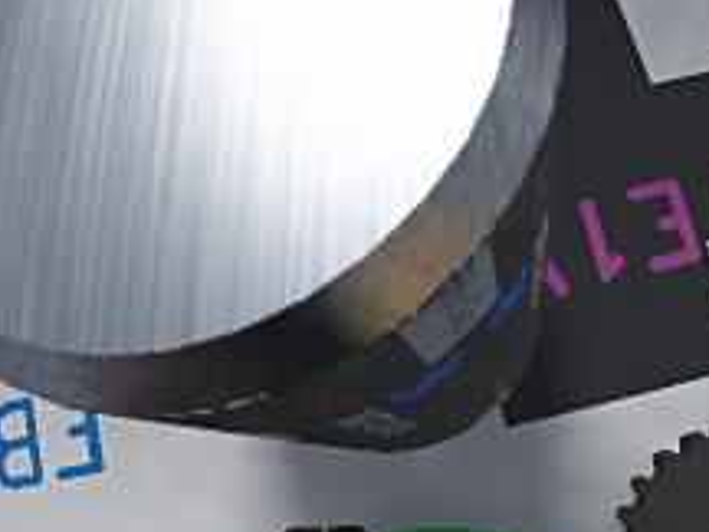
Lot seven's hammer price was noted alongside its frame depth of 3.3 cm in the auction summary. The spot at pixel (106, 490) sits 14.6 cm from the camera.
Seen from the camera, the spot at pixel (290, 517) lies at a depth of 13.8 cm.
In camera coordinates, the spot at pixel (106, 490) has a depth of 14.6 cm.
